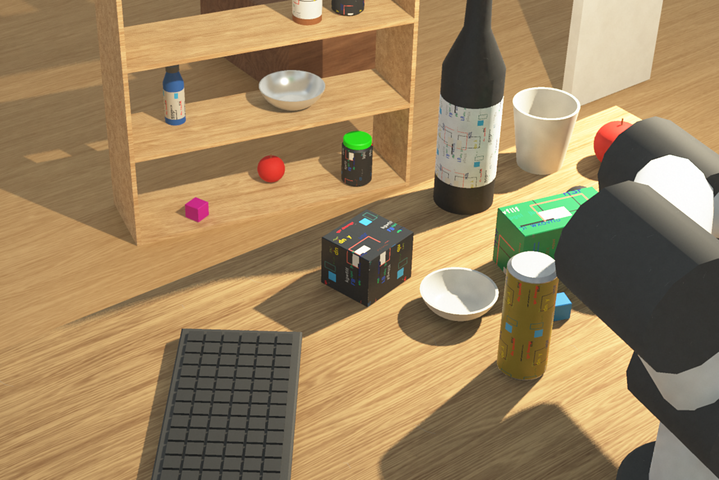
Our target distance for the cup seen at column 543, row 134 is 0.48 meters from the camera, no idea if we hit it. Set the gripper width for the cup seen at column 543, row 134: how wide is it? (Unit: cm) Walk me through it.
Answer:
Depth: about 169.9 cm
Edges: (514, 131), (572, 131)
Span in pixels = 572 - 514 = 58 px
Focal length: about 1320 px
Real span = depth * span in pixels / focal length = 169.9 * 58 / 1320 = 7.5 cm
